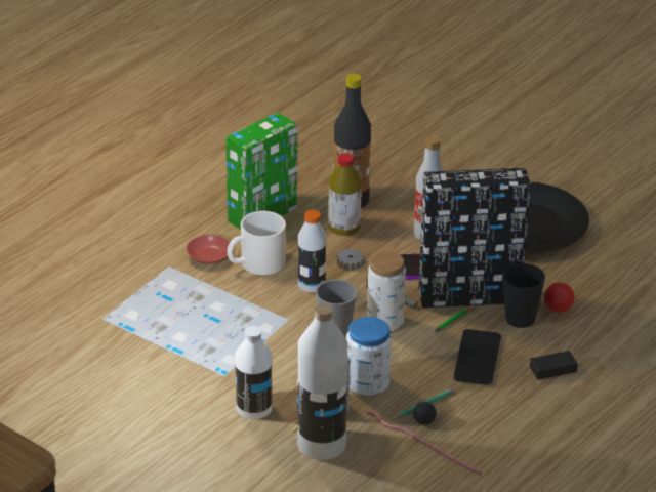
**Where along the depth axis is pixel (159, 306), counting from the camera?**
14.4 feet

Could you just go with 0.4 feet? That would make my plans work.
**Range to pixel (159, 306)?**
14.4 feet

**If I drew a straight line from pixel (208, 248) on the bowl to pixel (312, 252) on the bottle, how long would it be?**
0.9 feet

